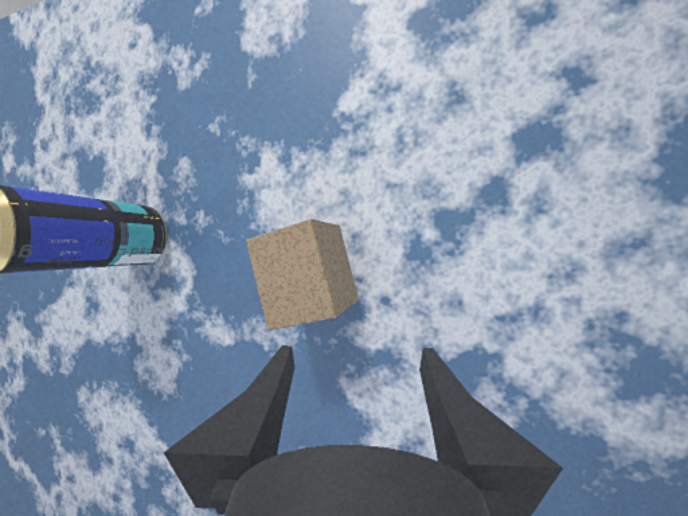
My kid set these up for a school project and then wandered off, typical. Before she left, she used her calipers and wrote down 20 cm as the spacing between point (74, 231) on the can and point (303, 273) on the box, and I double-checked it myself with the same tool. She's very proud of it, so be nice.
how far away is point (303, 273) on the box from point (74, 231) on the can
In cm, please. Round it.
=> From what you told me, 20 cm.
